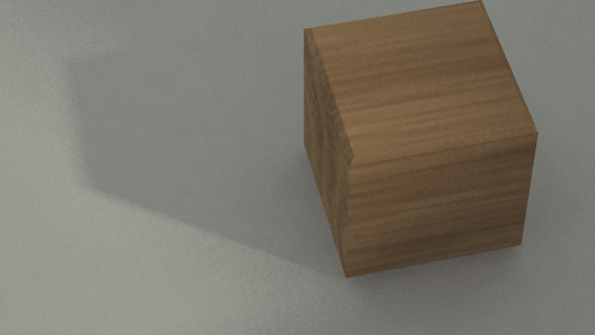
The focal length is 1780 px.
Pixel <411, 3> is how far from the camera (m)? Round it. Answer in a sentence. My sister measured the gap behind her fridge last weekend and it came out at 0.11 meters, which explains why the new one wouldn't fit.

The depth of pixel <411, 3> is 0.31 meters.

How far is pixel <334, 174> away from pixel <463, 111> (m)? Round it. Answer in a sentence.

The 3D distance between pixel <334, 174> and pixel <463, 111> comes to 0.02 meters.

